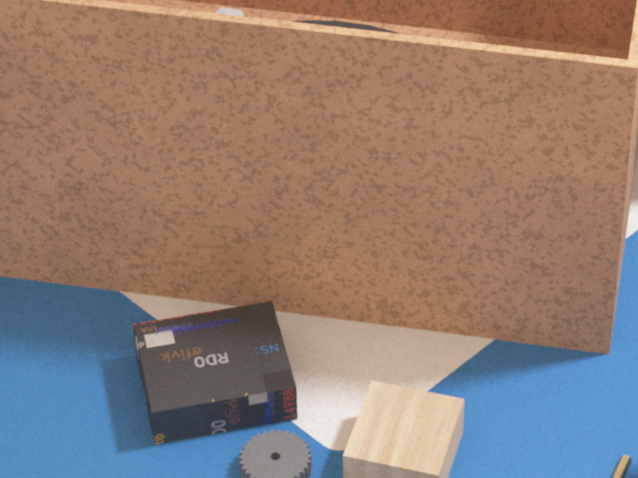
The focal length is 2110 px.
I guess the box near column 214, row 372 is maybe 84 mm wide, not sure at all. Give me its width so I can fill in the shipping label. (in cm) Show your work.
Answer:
Depth ~ 121.1 cm
Edges: (141, 384), (287, 358)
Span in pixels = sqrt((287 - 141)**2 + (384 - 358)**2) = 148 px
Physical span = depth * span in pixels / focal length = 121.1 * 148 / 2110 = 8.5 cm
